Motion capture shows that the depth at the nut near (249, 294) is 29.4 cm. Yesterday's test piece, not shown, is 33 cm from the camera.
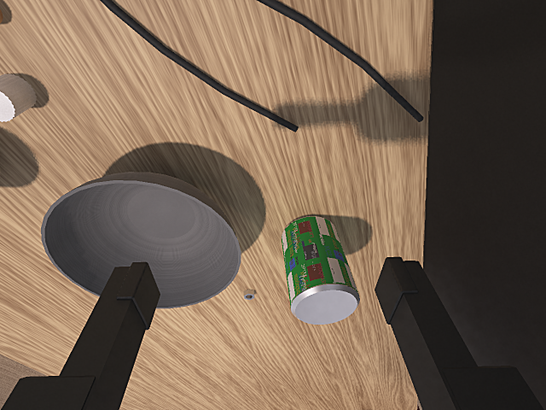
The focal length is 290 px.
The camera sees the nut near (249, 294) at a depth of 29.4 cm.
